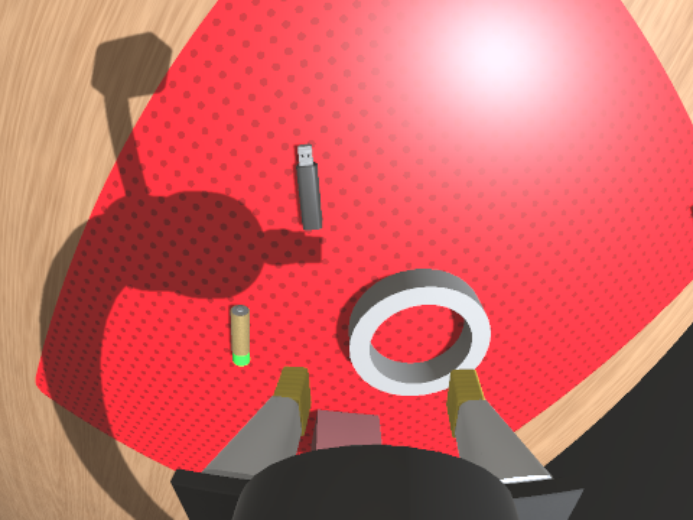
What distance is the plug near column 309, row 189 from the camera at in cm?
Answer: 24.6 cm
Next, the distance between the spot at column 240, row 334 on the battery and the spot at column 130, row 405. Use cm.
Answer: 17.8 cm
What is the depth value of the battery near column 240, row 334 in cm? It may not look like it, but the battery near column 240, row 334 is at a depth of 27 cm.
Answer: 27 cm
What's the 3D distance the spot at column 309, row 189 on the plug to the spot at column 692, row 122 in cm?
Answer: 27.3 cm
